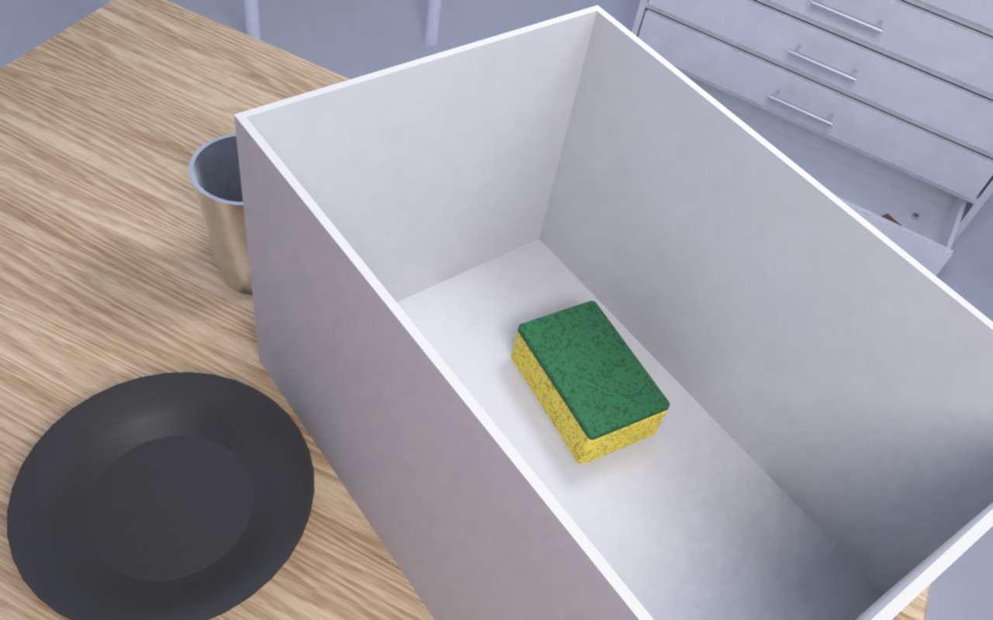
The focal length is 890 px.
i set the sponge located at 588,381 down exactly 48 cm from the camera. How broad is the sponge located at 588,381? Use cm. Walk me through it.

Distance from the camera = 48.0 cm (as stated)
Endpoints: (543, 407), (631, 351)
Span in the image = sqrt((631 - 543)^2 + (407 - 351)^2) = 104 px
Real span = distance from the camera * span in the image / focal length = 48.0 * 104 / 890 = 5.6 cm
